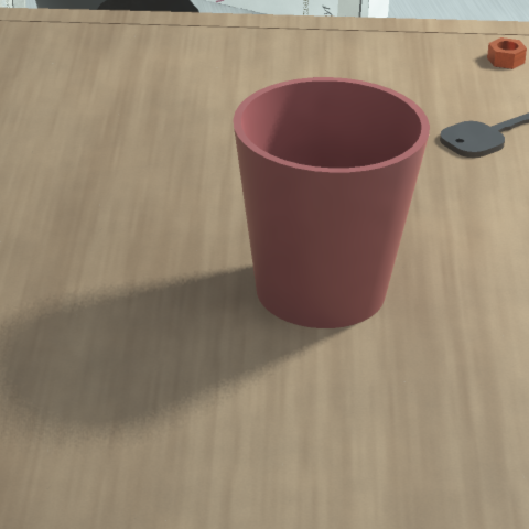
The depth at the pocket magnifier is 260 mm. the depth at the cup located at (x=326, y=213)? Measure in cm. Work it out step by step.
True span ~ 9.6 cm
Edge pixels: (279, 317), (344, 78)
Span in the image = sqrt((344 - 279)**2 + (317 - 78)**2) = 248 px
Focal length ~ 1680 px
Depth = focal length * true span / span in the image = 1680 * 9.6 / 248 = 65.0 cm
